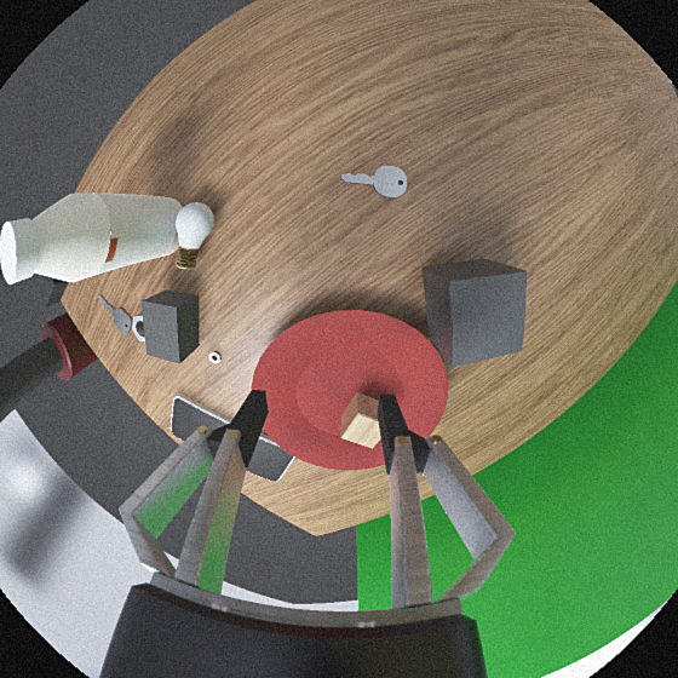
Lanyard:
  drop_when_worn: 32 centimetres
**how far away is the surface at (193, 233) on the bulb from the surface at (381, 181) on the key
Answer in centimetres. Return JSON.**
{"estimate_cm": 13.9}

